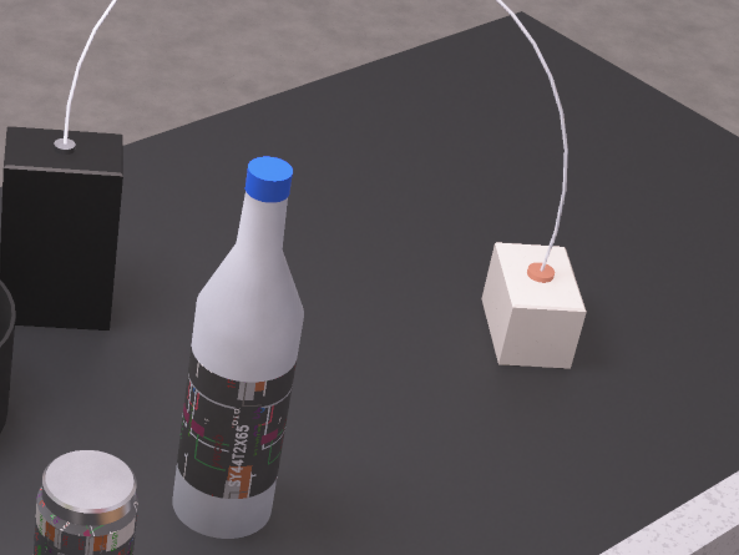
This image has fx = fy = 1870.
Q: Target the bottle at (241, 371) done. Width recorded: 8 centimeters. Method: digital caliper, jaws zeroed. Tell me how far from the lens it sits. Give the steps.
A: Physical size = 8.0 cm (as stated)
Opposite edges: (192, 339), (297, 356)
Size in pixels = √((297 − 192)² + (356 − 339)²) = 106 px
Depth = focal length × physical size / size in pixels = 1870 × 8.0 / 106 = 141.1 cm
